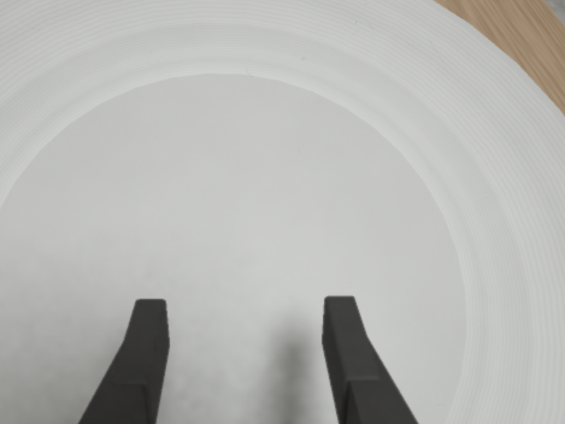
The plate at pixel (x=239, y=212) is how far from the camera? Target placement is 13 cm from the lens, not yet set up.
Approx. 17.4 cm
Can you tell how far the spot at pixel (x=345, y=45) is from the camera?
Approx. 19.8 cm
